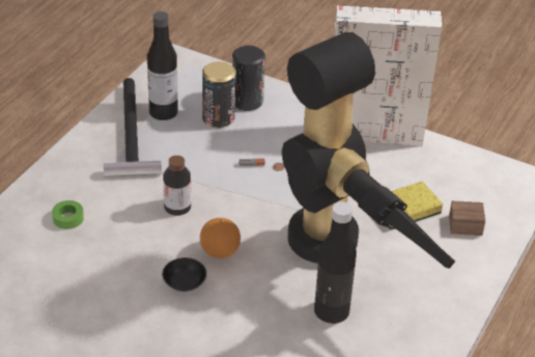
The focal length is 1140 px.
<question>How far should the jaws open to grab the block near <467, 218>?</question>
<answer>about 0.06 m</answer>
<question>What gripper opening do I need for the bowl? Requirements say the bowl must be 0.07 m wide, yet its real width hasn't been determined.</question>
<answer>about 0.08 m</answer>
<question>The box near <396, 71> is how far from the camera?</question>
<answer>about 2.12 m</answer>
